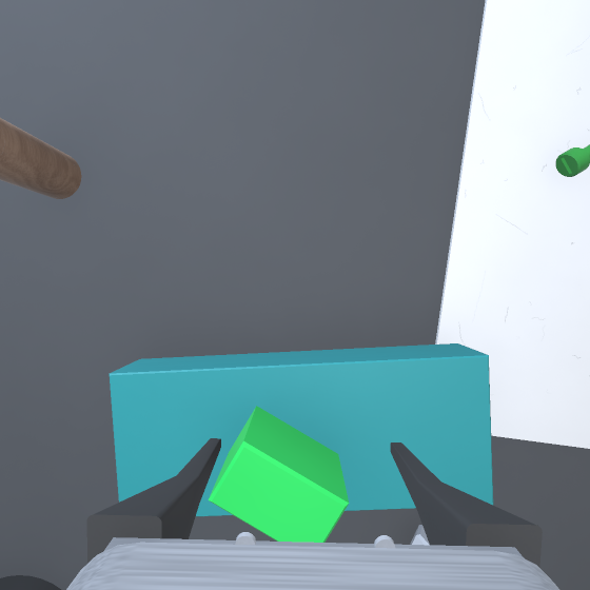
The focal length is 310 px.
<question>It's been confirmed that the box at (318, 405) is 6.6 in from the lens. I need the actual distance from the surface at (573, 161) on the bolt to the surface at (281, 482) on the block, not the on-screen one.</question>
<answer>About 9.1 in.</answer>
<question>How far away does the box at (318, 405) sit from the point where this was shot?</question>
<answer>6.6 in.</answer>
